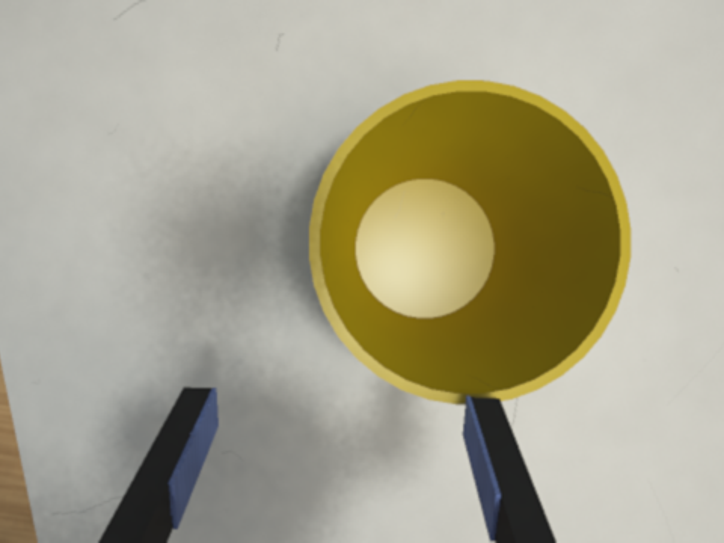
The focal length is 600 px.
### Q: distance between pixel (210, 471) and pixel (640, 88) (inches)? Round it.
about 9 inches

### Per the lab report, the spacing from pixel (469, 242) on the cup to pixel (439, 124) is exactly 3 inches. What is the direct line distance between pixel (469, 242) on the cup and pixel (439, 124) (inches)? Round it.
3 inches

